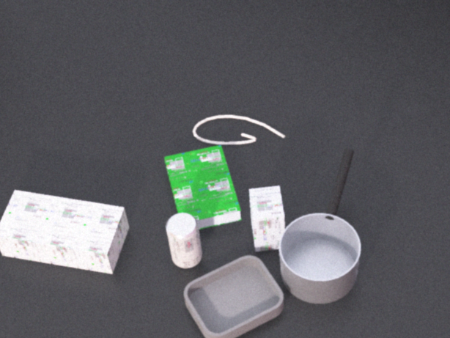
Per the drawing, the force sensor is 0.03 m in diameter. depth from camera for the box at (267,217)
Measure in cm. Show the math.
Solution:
True size ≈ 6.8 cm
Endpoints: (252, 220), (284, 216)
Size in the image = √((284 − 252)² + (220 − 216)²) = 32 px
Focal length ≈ 960 px
Distance from the camera = focal length × true size ÷ size in the image = 960 × 6.8 ÷ 32 = 204.0 cm
